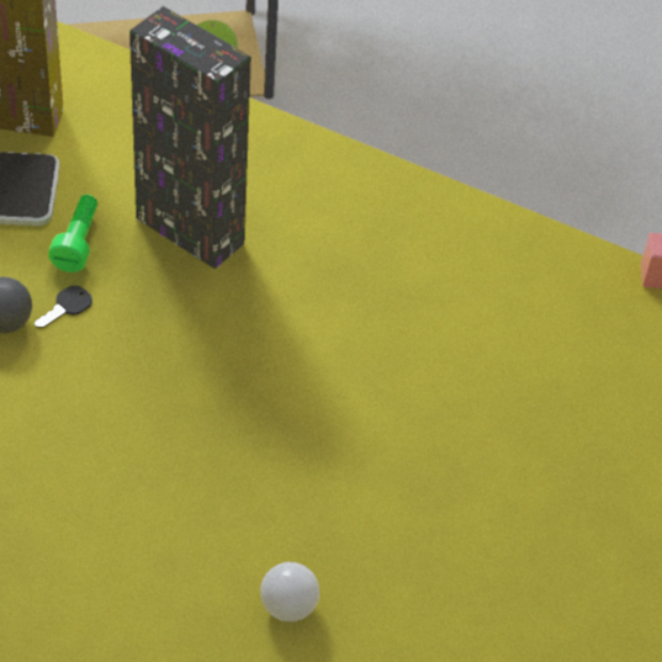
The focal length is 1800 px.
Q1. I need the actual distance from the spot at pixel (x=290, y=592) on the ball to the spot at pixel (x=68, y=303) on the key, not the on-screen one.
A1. About 327 mm.

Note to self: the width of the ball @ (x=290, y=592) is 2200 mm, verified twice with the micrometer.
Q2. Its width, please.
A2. 2200 mm can't be right. It looks like about 39 mm.

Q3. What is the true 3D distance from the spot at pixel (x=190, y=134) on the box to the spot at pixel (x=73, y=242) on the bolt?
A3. About 135 mm.

